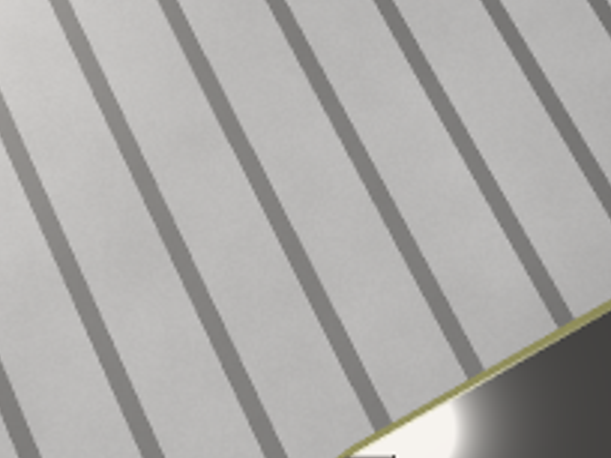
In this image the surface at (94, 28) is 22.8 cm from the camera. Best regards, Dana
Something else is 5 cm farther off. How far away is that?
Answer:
27.8 cm
